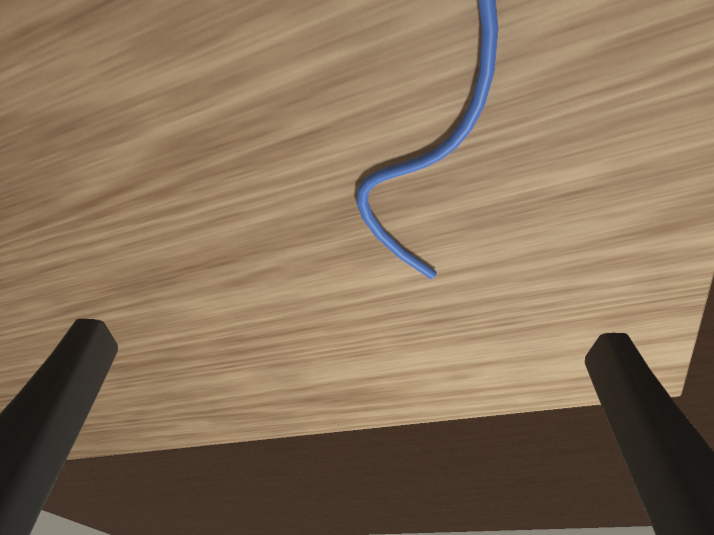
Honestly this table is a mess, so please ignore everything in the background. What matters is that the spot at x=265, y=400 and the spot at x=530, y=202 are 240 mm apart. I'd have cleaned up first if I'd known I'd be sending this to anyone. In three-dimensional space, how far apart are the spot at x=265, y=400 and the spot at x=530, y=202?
240 mm

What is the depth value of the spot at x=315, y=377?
The camera is 308 mm from the spot at x=315, y=377.

